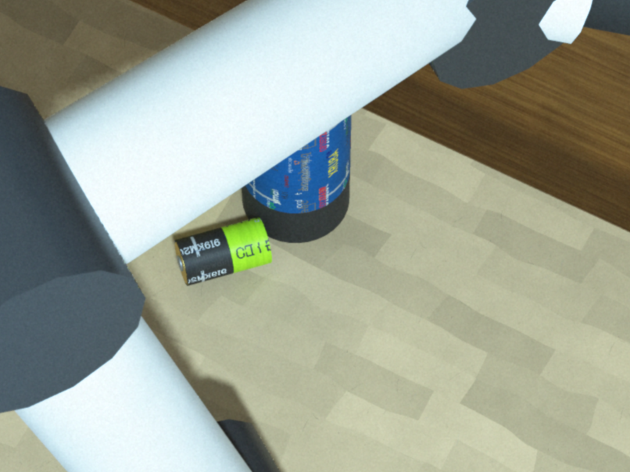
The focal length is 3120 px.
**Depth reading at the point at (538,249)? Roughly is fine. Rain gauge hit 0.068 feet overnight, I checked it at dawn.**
Roughly 7 feet.

